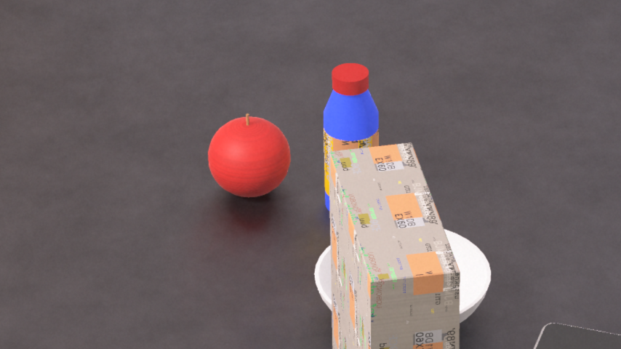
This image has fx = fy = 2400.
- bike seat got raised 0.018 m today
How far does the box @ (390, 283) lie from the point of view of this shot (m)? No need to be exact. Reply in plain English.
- 1.6 m.
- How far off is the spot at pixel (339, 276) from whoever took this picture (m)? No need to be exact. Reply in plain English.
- 1.7 m, roughly.
